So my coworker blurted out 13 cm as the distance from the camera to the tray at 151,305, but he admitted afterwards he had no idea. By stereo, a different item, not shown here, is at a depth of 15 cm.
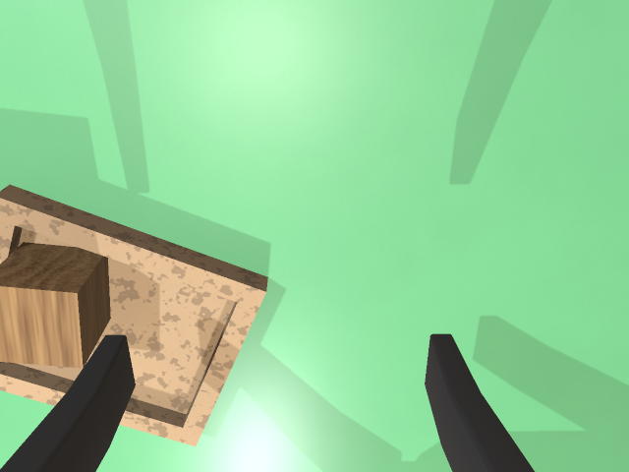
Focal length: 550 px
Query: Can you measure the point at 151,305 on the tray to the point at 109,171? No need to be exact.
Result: It comes to 5 cm.
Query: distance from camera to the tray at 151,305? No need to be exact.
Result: The tray at 151,305 sits about 20 cm away.
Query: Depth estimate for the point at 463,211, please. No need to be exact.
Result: Approximately 19 cm.
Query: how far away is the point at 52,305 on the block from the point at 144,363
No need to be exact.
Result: Roughly 5 cm in a straight line.
